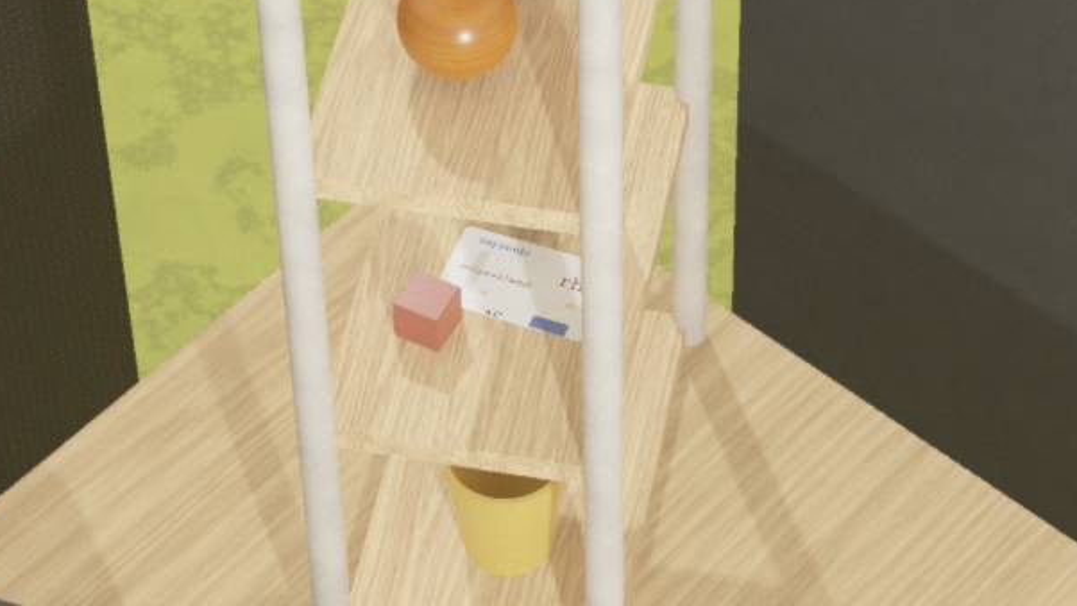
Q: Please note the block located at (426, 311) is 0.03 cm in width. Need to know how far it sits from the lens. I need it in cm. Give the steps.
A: 0.03 cm can't be right, so I'll go by the picture.
Actual size ~ 3.5 cm
Edge pixels: (397, 298), (458, 323)
Size in pixels = sqrt((458 - 397)**2 + (323 - 298)**2) = 66 px
Focal length ~ 4110 px
Distance = focal length * actual size / size in pixels = 4110 * 3.5 / 66 = 218.0 cm
